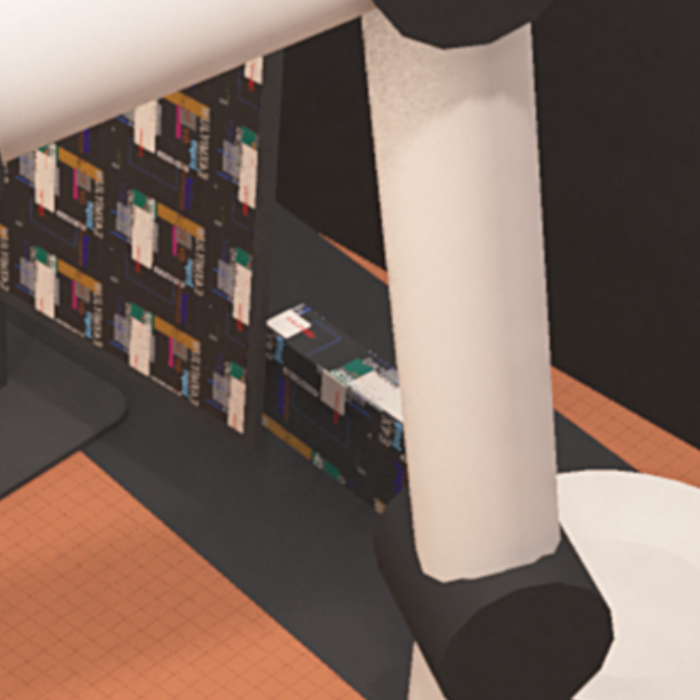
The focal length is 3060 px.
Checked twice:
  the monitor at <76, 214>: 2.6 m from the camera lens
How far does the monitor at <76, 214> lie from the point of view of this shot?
2.6 m
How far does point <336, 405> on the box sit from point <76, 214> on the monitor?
around 0.3 m
